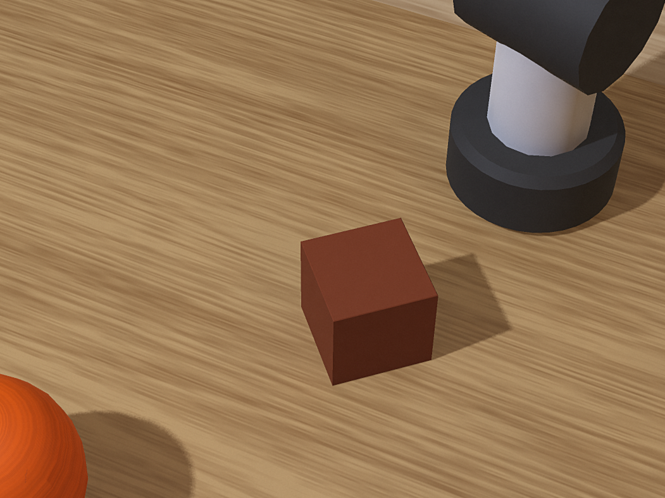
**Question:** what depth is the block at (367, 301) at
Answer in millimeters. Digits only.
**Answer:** 538

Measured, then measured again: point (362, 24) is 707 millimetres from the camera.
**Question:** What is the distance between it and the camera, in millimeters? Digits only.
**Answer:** 707

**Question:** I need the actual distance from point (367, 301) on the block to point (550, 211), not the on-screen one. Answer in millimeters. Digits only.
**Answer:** 108

